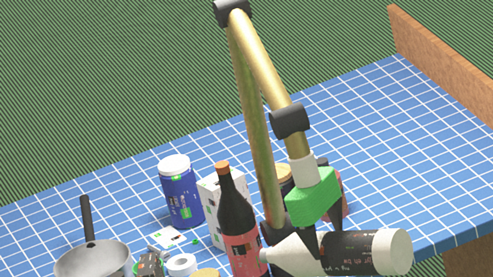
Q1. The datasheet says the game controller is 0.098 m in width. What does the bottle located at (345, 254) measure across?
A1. 0.09 m

